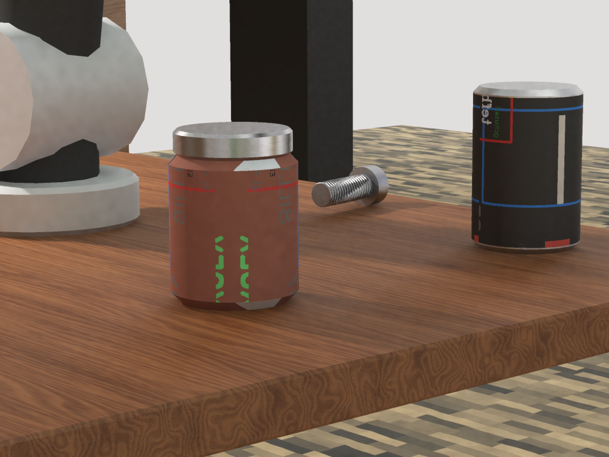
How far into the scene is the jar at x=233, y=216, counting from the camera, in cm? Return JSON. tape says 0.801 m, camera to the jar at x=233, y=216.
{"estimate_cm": 80.1}
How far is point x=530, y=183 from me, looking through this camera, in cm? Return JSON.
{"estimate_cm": 94.4}
